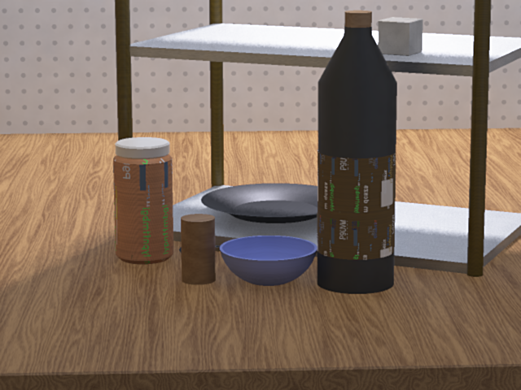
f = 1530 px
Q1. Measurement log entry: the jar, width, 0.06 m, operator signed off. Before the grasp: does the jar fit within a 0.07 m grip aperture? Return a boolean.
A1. true

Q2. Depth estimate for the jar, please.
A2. That's 1.58 m.

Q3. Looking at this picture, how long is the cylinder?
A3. It's 0.07 m long.

